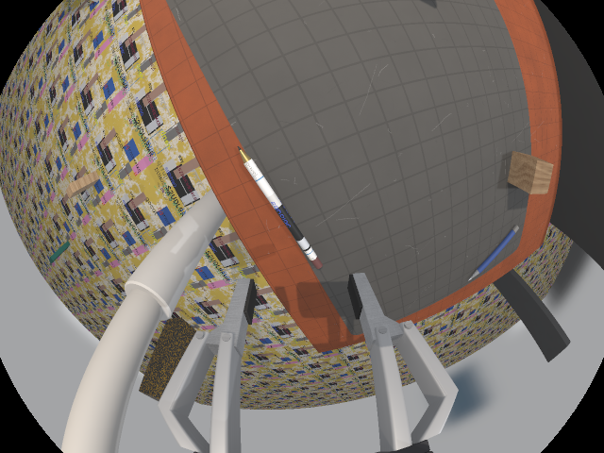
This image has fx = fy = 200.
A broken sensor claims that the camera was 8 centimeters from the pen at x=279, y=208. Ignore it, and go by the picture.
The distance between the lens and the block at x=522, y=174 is 14.7 centimeters.
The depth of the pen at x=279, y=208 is 18.2 centimeters.
